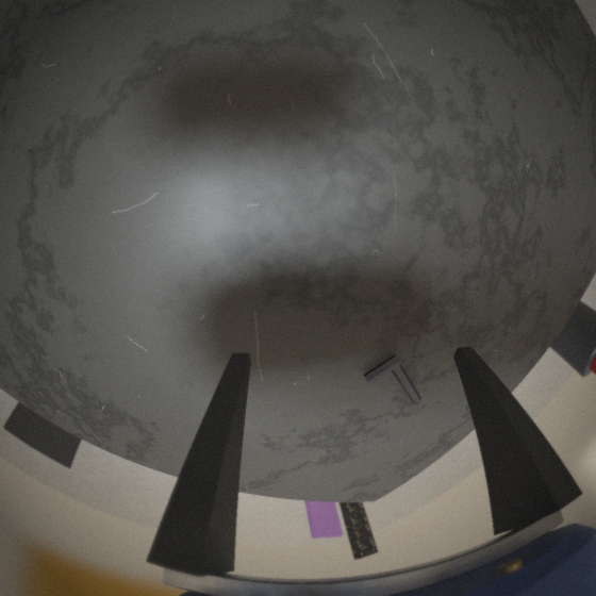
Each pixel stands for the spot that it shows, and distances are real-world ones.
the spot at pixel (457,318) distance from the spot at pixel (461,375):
2 in
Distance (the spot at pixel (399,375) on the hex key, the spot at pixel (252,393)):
3.1 in
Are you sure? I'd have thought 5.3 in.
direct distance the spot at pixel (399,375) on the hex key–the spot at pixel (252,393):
3.1 in
